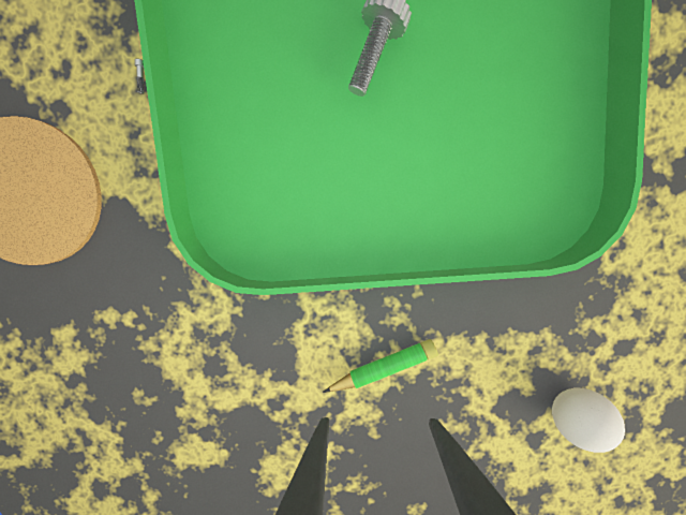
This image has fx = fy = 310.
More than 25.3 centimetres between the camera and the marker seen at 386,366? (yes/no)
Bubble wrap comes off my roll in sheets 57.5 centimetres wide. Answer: No
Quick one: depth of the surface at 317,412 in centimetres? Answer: 23.5 centimetres
